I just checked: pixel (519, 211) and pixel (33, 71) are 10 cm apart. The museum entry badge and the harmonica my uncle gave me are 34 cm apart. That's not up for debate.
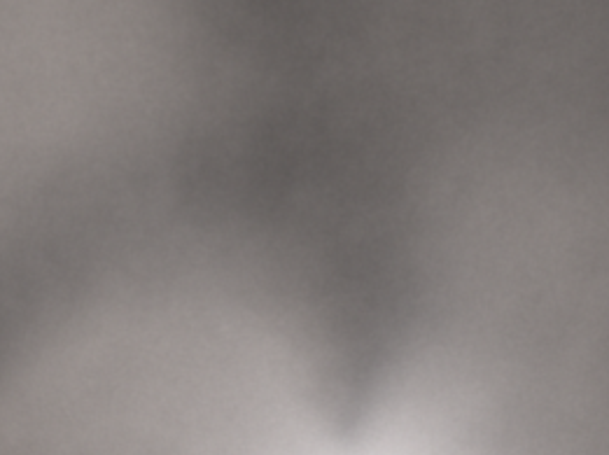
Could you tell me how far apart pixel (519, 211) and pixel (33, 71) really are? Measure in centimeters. 10 cm.
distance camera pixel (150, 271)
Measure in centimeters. 13 cm.
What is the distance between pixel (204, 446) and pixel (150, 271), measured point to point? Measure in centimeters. 5 cm.
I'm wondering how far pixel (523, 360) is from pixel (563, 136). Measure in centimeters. 5 cm.
